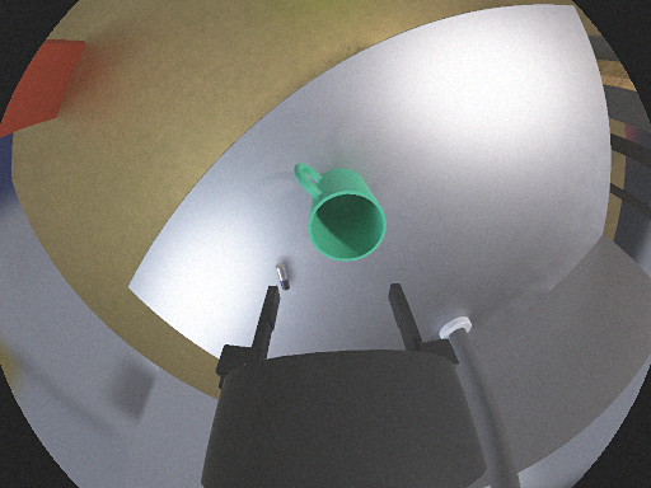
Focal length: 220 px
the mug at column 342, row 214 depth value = 12 inches
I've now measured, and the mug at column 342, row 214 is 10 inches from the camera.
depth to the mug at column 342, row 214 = 10 inches
